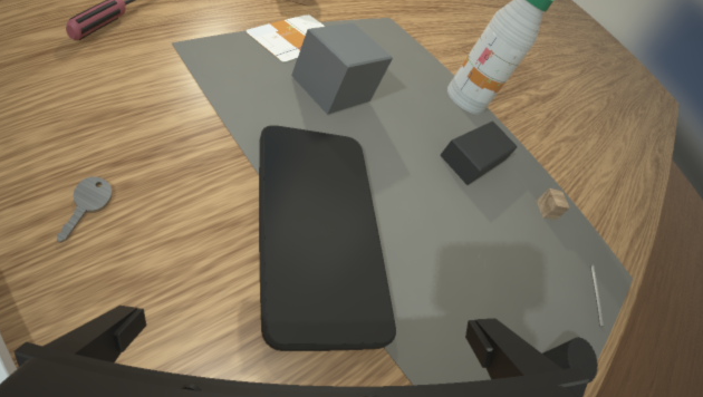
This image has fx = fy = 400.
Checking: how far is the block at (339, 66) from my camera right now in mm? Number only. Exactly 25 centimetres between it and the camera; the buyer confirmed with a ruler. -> 250
